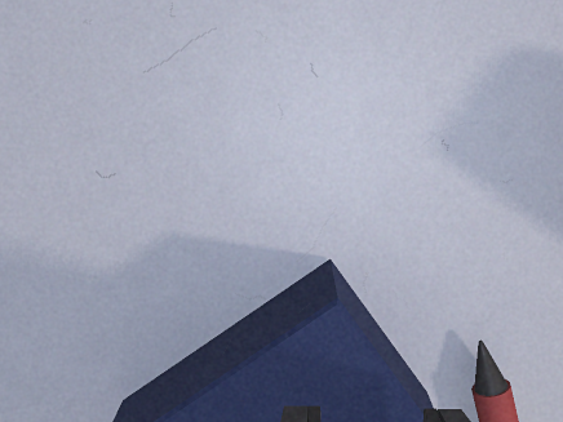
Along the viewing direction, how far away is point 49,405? ~5.4 inches.
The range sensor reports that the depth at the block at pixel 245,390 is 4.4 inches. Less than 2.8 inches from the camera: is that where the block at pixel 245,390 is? Nope.
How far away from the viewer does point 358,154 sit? ~5 inches.
